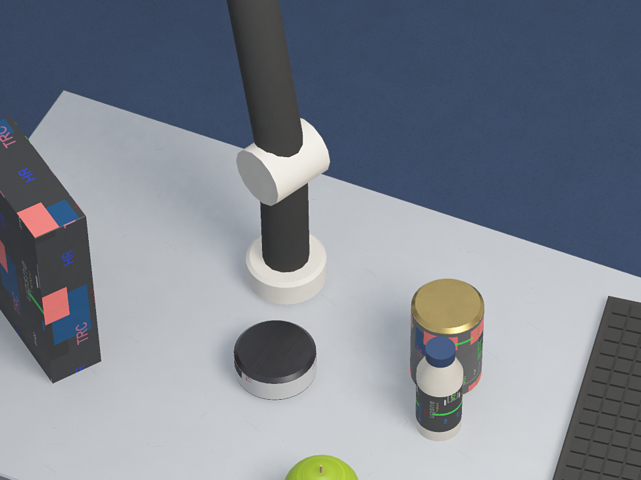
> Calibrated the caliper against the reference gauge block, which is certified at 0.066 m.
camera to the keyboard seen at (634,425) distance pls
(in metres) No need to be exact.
3 m
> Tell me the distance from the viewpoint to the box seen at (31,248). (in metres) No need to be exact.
2.9 m
